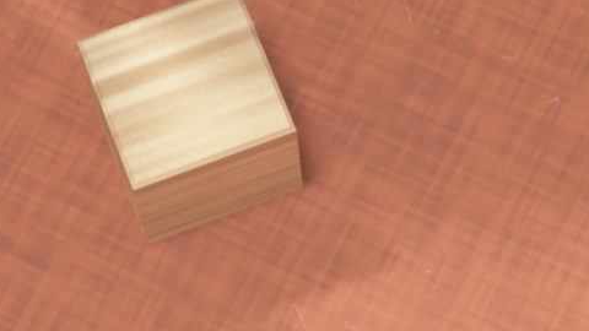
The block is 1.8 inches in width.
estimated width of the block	1.8 inches
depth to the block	32.4 inches
